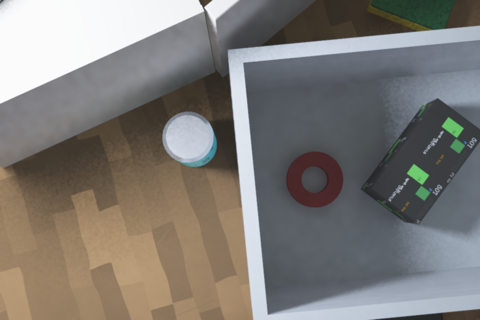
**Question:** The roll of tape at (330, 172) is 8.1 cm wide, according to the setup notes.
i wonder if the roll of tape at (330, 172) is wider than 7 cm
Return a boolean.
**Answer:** True

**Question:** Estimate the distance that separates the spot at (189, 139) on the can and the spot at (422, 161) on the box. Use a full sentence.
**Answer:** The segment joining the spot at (189, 139) on the can and the spot at (422, 161) on the box has a length of 32.1 cm.

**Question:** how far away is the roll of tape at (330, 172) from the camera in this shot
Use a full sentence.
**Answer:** In camera coordinates, the roll of tape at (330, 172) has a depth of 116.5 cm.

